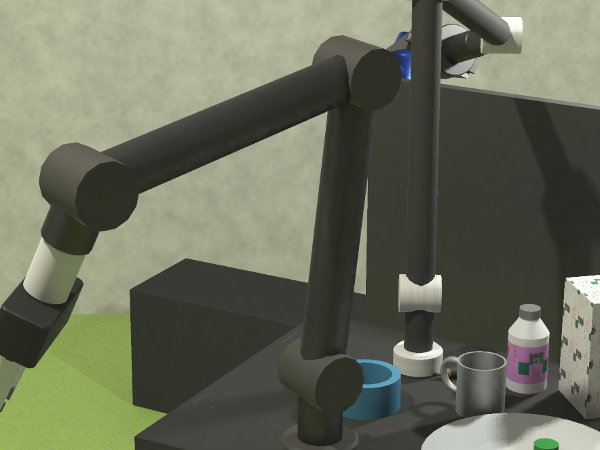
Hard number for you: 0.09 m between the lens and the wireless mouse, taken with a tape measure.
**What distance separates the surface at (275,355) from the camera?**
2.72 m.

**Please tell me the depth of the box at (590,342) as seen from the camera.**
2.47 m.

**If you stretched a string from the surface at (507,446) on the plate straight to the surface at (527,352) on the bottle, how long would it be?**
0.19 m.

